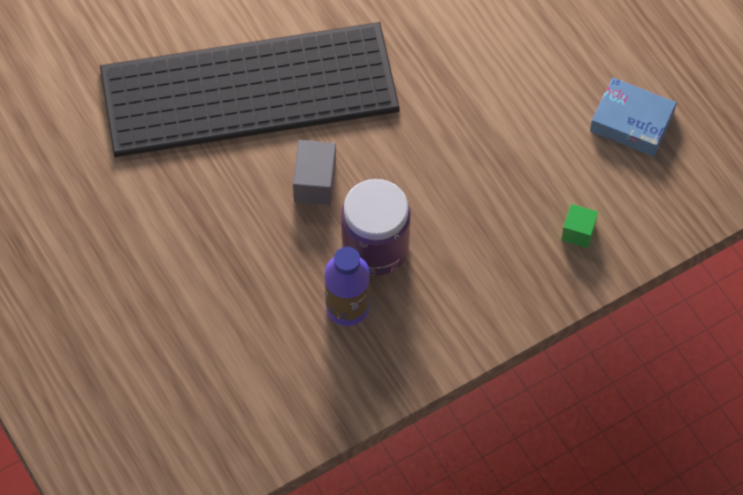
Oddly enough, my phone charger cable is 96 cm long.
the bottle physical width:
5 cm
